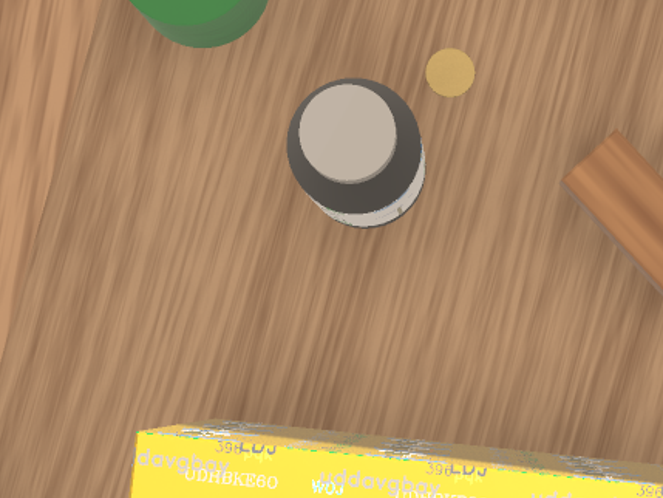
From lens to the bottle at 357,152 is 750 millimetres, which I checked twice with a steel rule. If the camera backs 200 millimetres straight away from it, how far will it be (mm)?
950 millimetres

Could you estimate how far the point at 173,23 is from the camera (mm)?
about 830 millimetres

